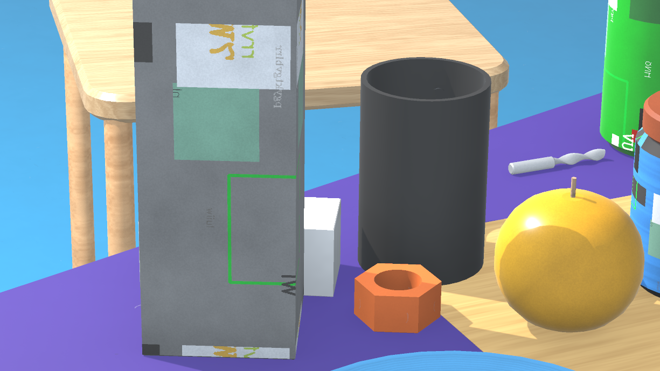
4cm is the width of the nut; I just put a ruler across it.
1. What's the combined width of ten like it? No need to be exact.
40cm
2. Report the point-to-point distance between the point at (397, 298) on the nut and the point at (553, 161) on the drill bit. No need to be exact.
22cm
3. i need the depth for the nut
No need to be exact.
92cm
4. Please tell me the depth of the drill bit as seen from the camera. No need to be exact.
111cm
